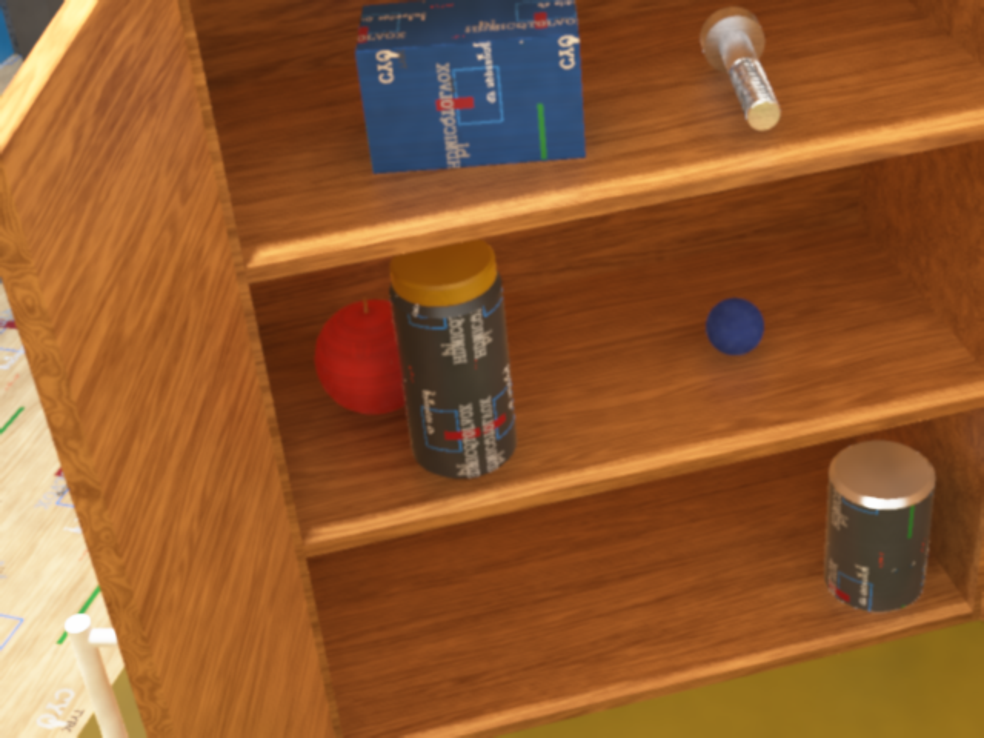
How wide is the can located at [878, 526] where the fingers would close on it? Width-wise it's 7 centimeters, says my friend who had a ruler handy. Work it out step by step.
Actual size = 7.0 cm (as stated)
So the width is 7.0 cm.
